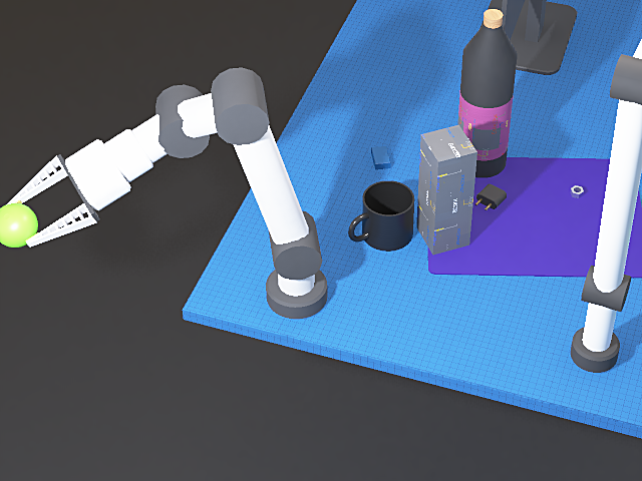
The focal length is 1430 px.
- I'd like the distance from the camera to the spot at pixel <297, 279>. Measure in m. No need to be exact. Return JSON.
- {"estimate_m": 2.2}
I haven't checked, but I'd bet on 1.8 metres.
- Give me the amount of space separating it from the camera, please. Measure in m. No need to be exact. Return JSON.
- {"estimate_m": 2.2}
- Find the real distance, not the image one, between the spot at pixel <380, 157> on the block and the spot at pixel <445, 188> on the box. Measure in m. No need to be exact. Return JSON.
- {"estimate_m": 0.3}
